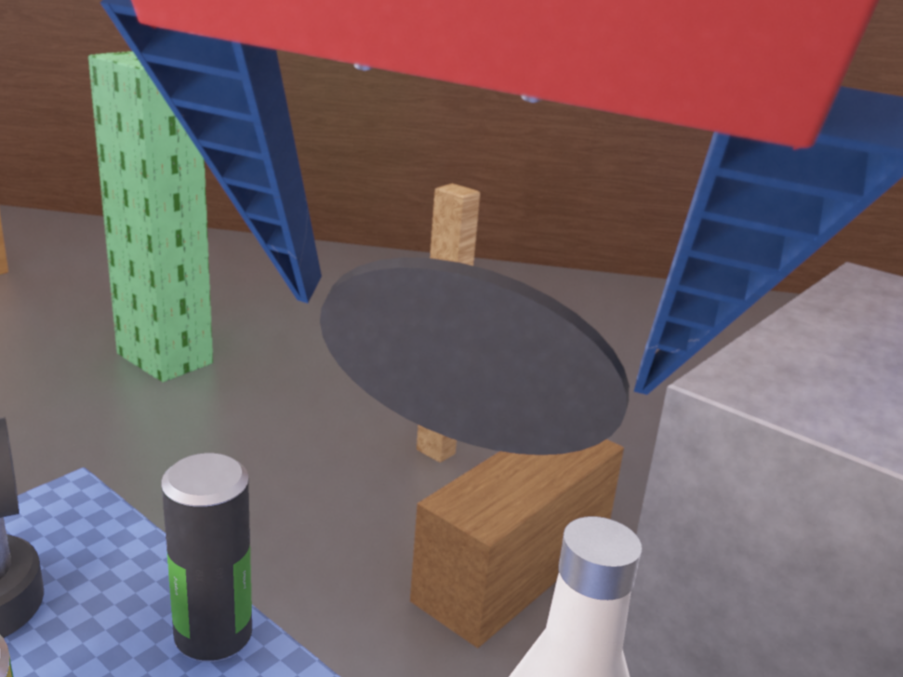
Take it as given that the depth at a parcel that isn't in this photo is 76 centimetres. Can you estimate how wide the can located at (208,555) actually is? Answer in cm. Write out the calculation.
Depth ≈ 55.3 cm
Edge pixels: (167, 558), (250, 556)
Size in the image = √((250 - 167)² + (558 - 556)²) = 83 px
Focal length ≈ 880 px
Real size = depth · size in the image / focal length = 55.3 · 83 / 880 = 5.2 cm
